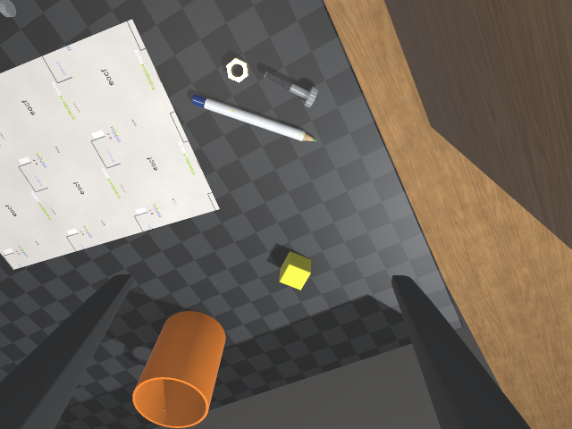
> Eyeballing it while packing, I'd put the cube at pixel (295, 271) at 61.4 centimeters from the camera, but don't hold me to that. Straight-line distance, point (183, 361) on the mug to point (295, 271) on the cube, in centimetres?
About 16.9 centimeters apart.
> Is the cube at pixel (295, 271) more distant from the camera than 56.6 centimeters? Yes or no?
no
